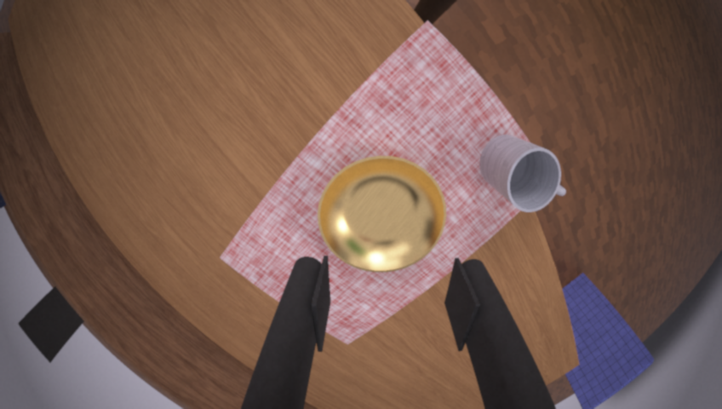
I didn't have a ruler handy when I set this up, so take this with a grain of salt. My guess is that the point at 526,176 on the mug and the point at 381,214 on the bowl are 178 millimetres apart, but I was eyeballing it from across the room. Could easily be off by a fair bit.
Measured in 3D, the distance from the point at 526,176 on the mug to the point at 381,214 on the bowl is 194 millimetres.
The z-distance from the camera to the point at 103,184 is 338 millimetres.
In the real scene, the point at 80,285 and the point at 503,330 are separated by 631 millimetres, point to point.
